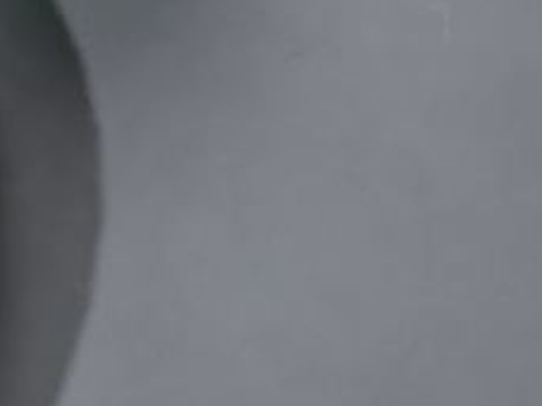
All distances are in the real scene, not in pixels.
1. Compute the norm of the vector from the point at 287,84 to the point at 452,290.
45mm
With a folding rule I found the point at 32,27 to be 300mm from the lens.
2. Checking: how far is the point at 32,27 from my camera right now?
300mm
